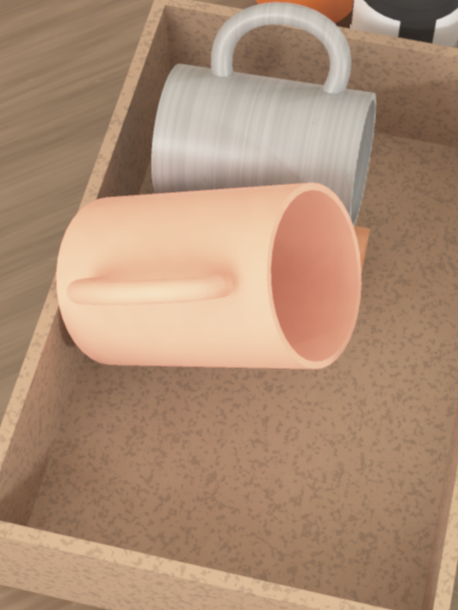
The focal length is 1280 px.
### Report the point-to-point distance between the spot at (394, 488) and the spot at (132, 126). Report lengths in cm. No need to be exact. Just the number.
22

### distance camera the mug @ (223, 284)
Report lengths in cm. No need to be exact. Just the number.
51

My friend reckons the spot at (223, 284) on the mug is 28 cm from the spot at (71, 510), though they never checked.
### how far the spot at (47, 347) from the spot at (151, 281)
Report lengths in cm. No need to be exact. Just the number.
9

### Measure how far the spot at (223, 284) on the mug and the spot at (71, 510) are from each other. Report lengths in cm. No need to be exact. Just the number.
16

